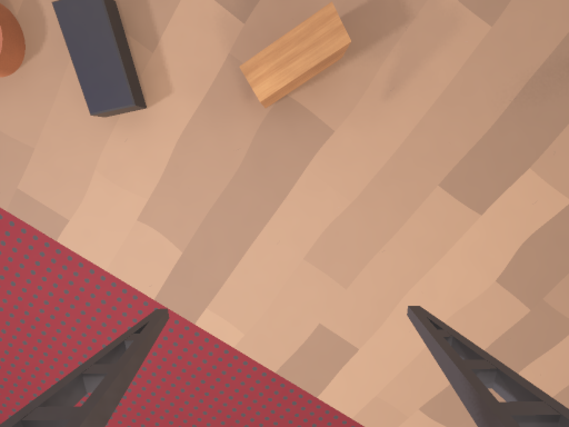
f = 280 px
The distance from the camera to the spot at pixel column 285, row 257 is 27 cm.
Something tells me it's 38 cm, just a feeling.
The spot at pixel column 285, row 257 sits 27 cm from the camera.
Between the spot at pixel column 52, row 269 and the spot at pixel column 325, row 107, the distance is 154 cm.
